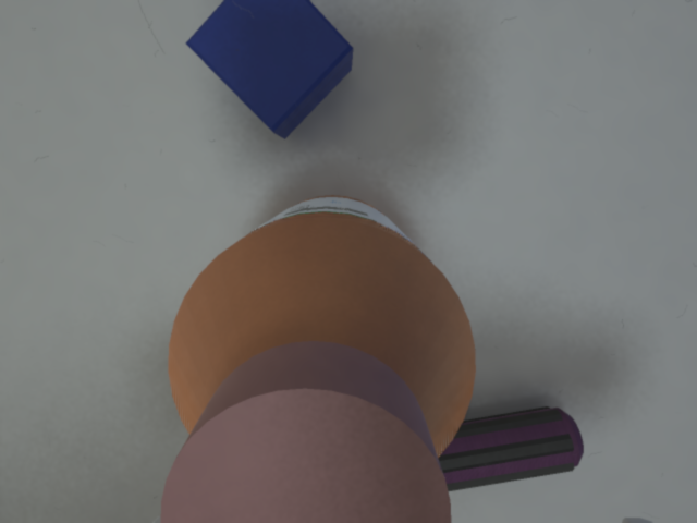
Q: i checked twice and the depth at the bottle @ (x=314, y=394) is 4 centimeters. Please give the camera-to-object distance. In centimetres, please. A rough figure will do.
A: 4
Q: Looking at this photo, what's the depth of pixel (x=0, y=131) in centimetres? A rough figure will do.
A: 14
